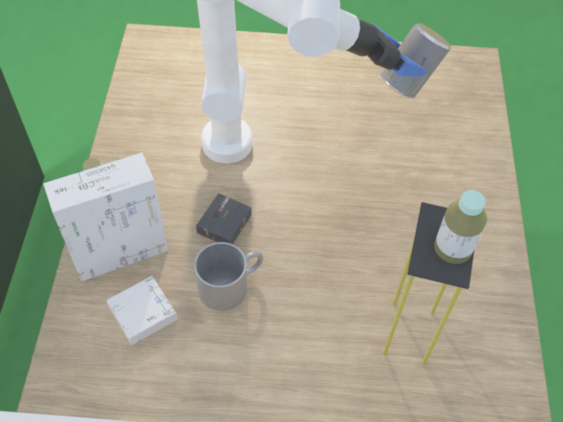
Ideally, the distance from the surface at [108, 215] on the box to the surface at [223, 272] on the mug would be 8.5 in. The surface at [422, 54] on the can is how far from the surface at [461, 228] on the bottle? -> 16.1 in.
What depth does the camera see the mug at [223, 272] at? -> 51 in.
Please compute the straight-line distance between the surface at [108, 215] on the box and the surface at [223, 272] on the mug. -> 9.4 in.
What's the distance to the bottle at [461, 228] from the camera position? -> 36.1 in.
